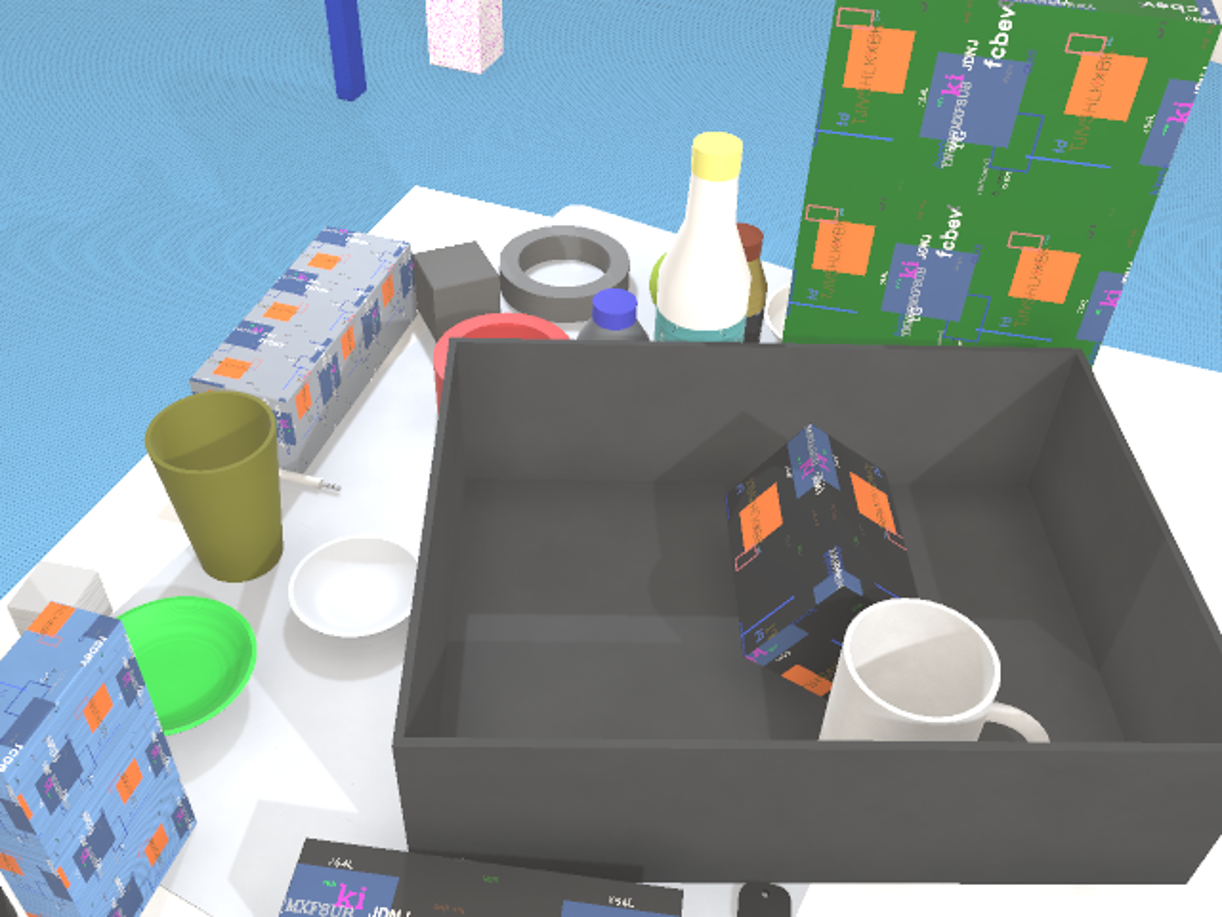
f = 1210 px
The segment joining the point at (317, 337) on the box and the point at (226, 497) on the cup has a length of 17.4 cm.
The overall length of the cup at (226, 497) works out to 11.7 cm.
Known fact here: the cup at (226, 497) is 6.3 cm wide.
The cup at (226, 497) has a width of 6.3 cm.
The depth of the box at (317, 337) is 79.3 cm.
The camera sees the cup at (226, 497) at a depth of 66.4 cm.
